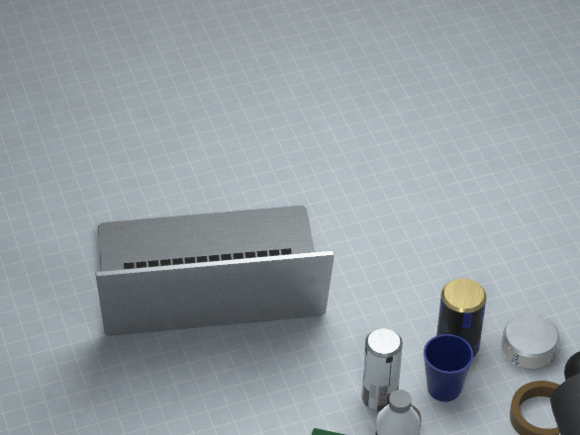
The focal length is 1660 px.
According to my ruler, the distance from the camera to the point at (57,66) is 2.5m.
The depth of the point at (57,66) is 2.5m.
